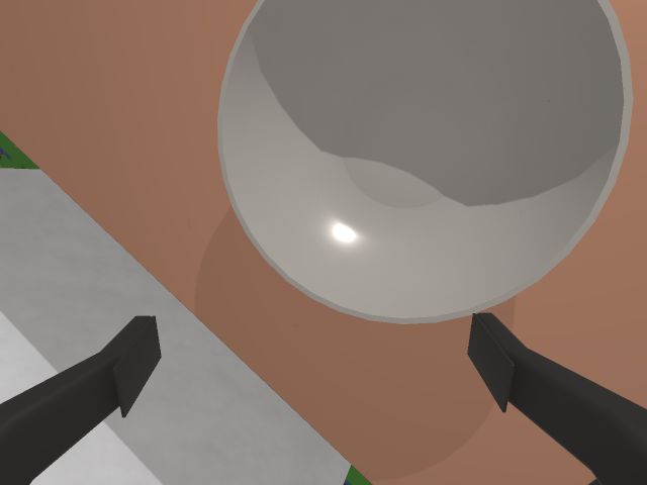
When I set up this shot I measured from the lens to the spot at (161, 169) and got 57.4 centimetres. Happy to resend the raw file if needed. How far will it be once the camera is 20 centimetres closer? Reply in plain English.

That comes to 37.4 centimetres.

